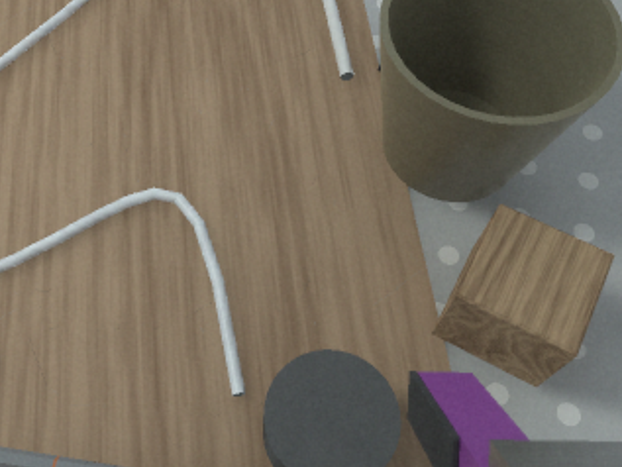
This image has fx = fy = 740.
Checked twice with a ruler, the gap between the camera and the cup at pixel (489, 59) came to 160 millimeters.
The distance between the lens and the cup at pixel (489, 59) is 160 millimeters.
